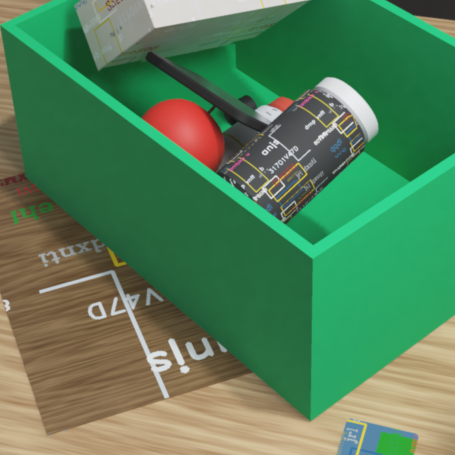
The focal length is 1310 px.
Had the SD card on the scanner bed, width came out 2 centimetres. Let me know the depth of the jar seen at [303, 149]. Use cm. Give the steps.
Actual size ≈ 6.3 cm
Endpoints: (274, 120), (331, 181)
Size in the image = √((331 − 274)² + (181 − 120)²) = 83 px
Depth = focal length × actual size ÷ size in the image = 1310 × 6.3 ÷ 83 = 99.4 cm
